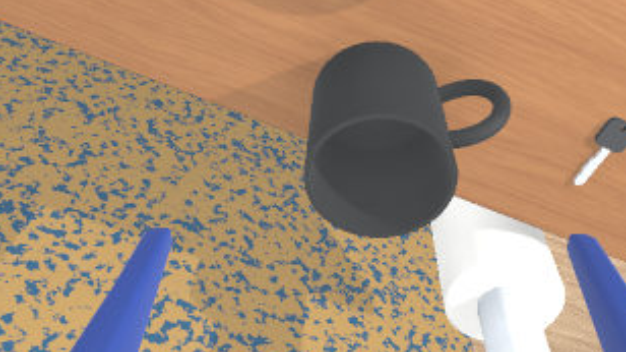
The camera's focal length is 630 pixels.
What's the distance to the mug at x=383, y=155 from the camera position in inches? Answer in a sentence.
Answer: I'd say 16.3 inches.
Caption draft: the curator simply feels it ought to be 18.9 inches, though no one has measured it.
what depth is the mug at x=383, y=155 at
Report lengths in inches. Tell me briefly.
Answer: Depth: 16.3 inches.
